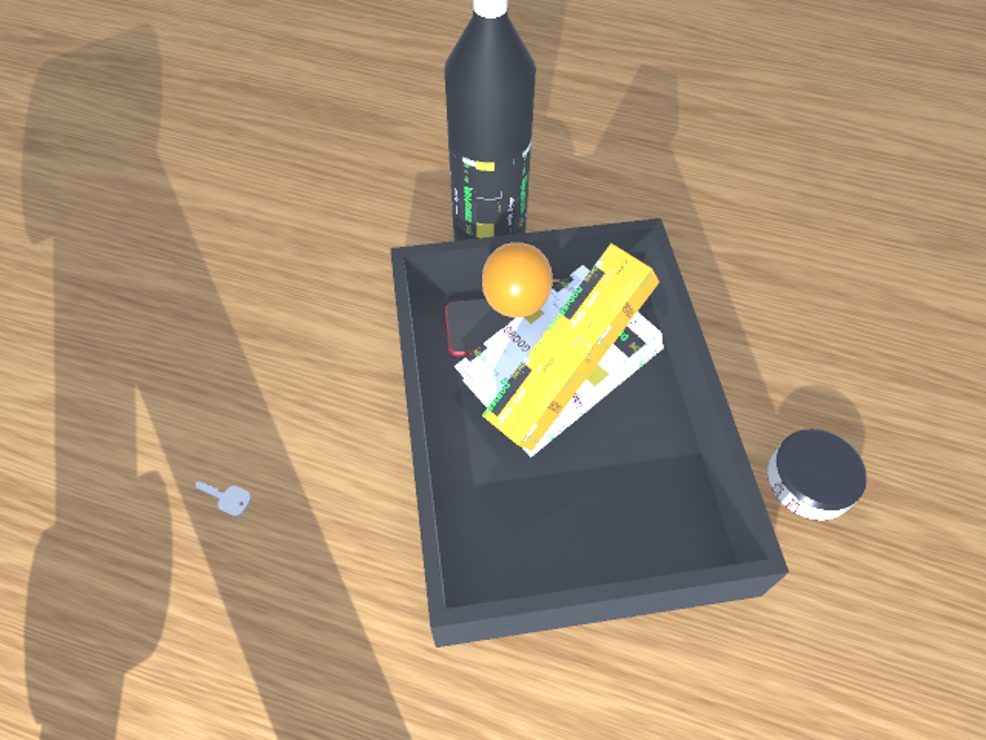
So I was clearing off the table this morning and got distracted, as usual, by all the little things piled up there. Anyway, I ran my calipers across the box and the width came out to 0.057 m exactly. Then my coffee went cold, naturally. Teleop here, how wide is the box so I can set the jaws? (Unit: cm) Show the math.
True span ≈ 5.7 cm (your figure)
So the width is 5.7 cm.
